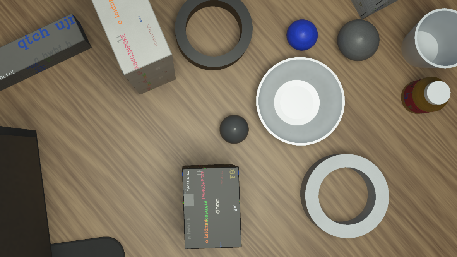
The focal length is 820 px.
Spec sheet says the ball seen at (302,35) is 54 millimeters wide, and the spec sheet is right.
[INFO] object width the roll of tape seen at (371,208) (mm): 149
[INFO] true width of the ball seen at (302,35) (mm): 54
